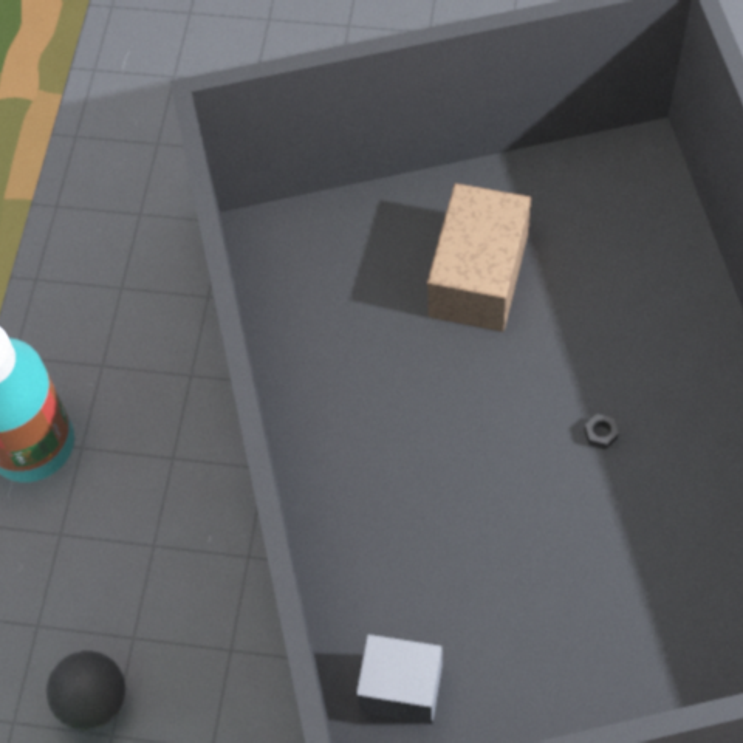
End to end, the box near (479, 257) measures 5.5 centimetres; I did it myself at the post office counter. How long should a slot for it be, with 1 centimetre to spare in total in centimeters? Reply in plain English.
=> That comes to 6.5 centimetres.
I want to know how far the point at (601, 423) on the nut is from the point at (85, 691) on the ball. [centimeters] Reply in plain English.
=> Between the point at (601, 423) on the nut and the point at (85, 691) on the ball, the distance is 22.2 centimetres.
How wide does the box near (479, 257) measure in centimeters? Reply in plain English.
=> The physical width of the box near (479, 257) comes out to 3.3 centimetres.
